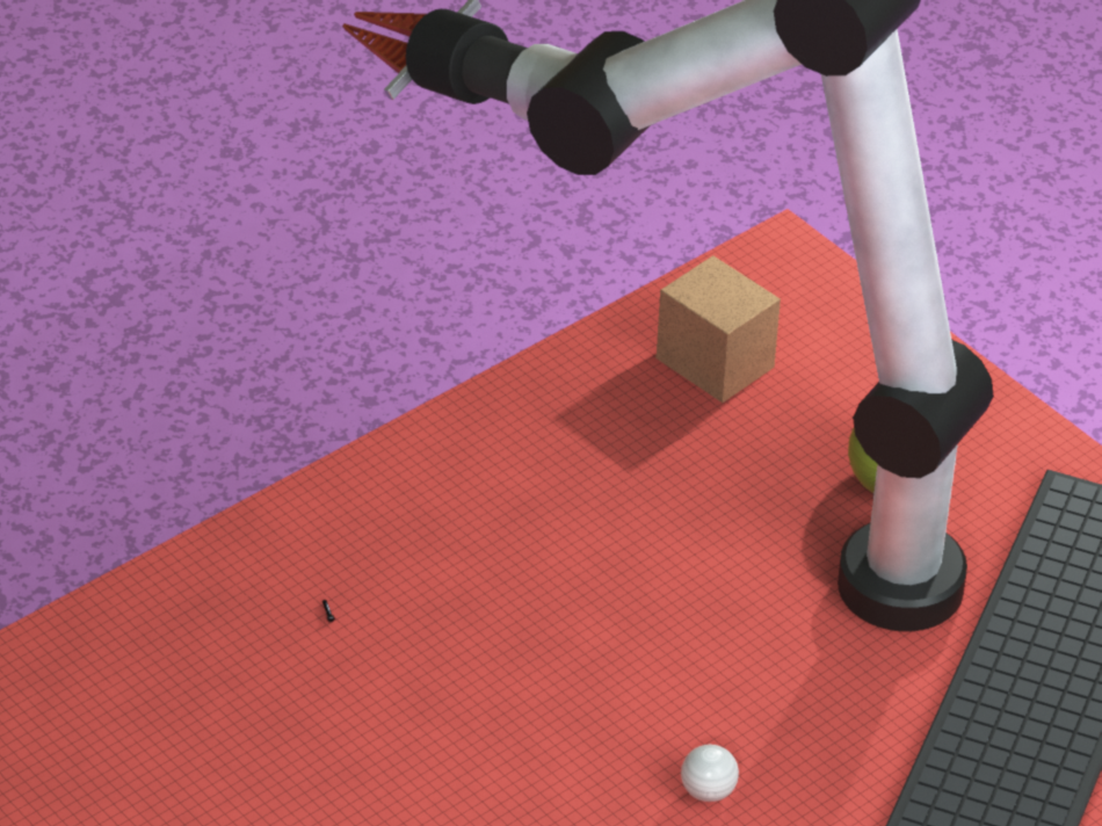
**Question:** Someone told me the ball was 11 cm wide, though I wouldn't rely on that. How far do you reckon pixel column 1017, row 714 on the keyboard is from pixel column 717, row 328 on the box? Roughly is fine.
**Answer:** ~43 cm

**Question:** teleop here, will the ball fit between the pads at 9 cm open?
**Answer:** Yes

